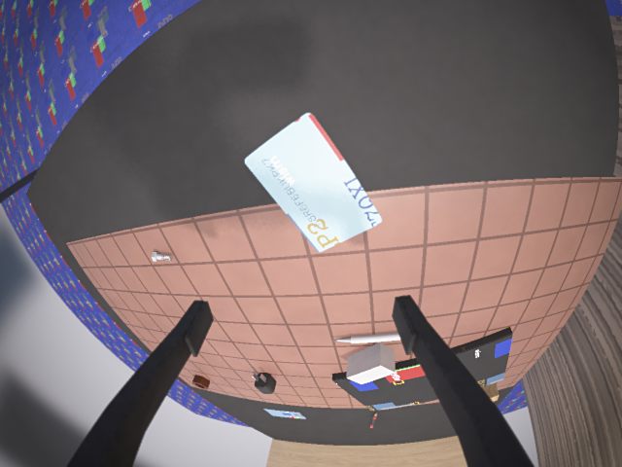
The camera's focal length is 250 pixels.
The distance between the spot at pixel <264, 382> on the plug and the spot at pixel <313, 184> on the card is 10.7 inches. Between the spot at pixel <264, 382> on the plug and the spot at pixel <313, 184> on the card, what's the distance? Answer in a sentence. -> It comes to 10.7 inches.
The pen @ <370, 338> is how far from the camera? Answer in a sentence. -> The depth is 8.4 inches.
